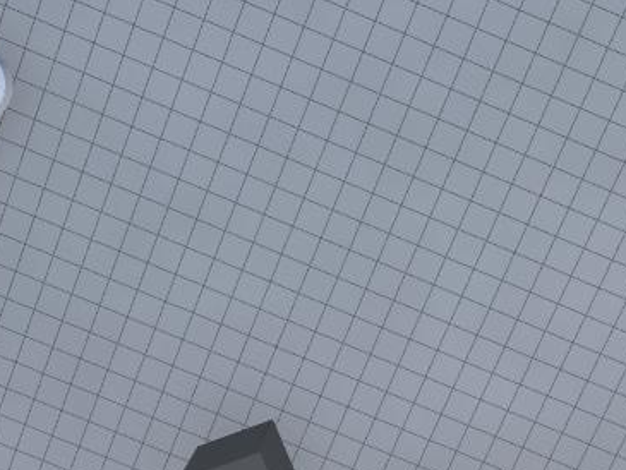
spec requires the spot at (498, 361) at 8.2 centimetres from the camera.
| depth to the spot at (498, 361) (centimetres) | 24.2 |
